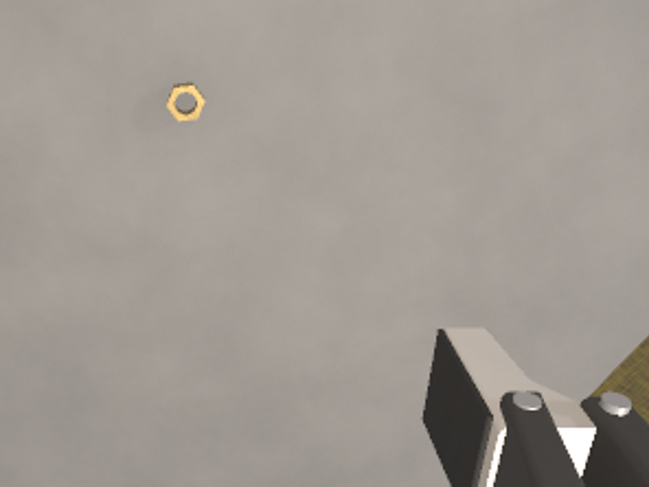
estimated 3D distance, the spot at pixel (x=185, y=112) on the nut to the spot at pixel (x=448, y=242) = 159 millimetres
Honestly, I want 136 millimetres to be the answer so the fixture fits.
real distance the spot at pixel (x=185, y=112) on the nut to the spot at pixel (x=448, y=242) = 159 millimetres
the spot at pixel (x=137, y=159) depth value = 364 millimetres
